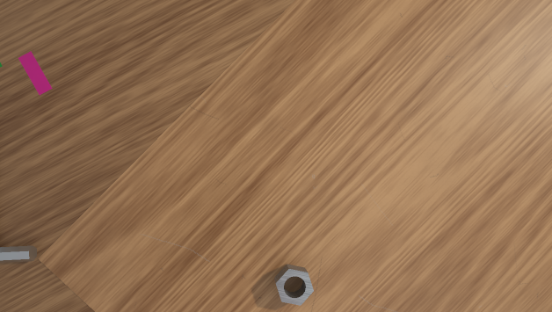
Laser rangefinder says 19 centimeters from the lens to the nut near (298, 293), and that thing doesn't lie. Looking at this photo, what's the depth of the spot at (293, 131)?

The depth is 20 centimeters.

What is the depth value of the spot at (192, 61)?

It's 19 centimeters away.

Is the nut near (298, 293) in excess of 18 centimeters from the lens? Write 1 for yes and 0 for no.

1

